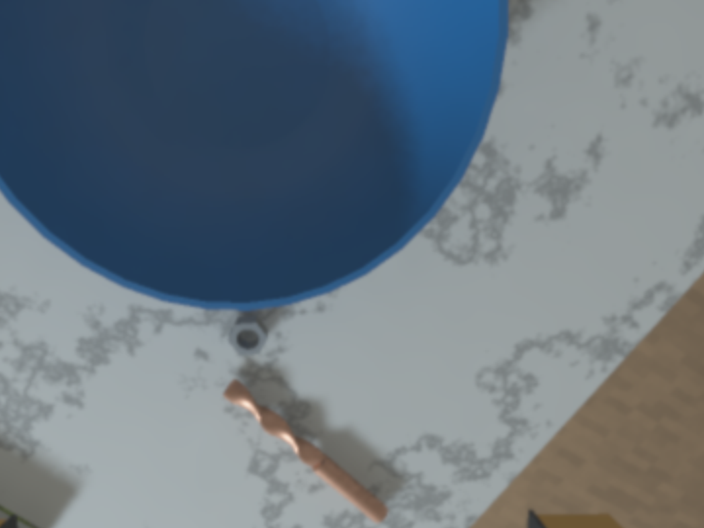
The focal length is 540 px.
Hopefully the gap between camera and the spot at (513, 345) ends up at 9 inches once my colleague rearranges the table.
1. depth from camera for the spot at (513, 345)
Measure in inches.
roughly 11 inches
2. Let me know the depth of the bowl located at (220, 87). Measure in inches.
roughly 8 inches
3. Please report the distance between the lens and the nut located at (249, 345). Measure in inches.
roughly 10 inches
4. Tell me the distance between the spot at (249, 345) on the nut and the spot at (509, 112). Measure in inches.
roughly 6 inches
